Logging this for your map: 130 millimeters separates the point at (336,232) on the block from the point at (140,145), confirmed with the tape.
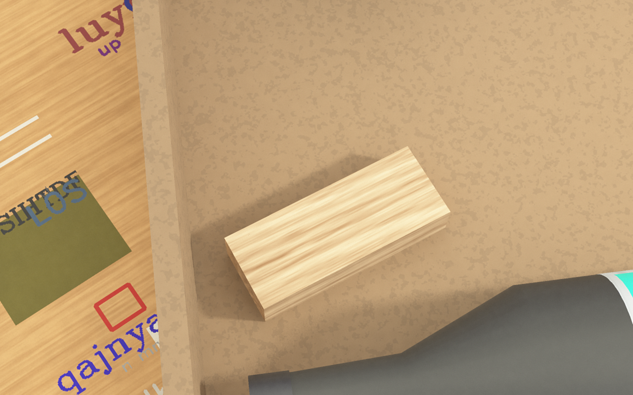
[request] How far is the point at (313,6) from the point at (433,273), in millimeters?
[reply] Approx. 182 millimeters
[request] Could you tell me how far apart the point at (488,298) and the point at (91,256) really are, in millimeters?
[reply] Approx. 215 millimeters
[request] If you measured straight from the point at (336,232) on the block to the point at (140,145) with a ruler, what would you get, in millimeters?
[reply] 130 millimeters
